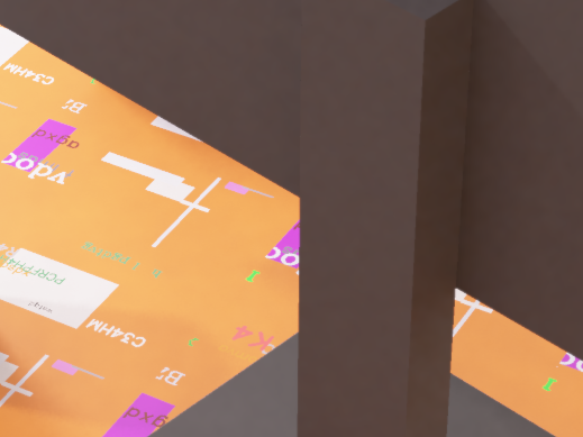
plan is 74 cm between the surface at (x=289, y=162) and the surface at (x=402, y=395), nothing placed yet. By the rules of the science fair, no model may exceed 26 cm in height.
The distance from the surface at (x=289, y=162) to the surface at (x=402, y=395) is 10.1 cm.
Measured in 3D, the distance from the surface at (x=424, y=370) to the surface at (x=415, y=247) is 6.4 cm.
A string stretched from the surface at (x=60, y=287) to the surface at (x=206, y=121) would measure 19.9 cm.
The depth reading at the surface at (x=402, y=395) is 87.1 cm.
